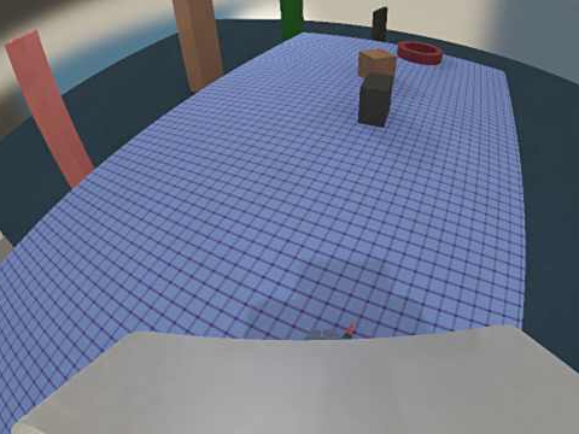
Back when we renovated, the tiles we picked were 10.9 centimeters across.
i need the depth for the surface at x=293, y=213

Somewhere near 32.1 centimeters.

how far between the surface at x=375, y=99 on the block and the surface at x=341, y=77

Close to 18.7 centimeters.

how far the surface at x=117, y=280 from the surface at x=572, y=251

They're about 194.8 centimeters apart.

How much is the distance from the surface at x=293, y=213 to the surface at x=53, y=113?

It's about 116 centimeters.

